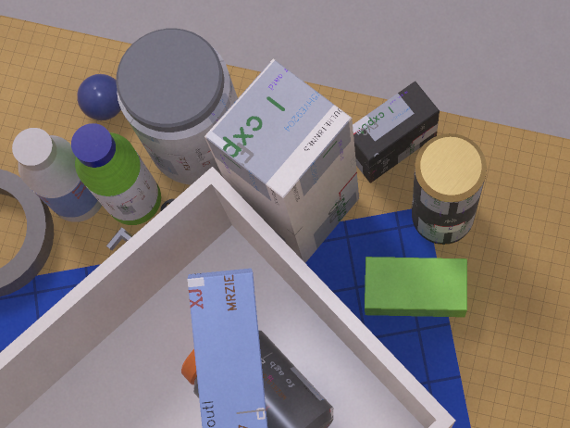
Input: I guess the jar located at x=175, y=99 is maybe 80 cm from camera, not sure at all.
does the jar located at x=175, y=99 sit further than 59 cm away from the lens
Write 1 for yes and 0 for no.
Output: 1
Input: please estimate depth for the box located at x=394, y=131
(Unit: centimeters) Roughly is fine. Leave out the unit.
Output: 92
